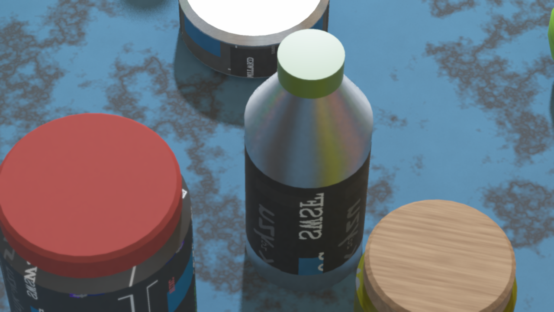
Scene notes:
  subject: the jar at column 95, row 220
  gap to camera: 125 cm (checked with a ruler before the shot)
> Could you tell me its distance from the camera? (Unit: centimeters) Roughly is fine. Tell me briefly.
125 cm from the camera.
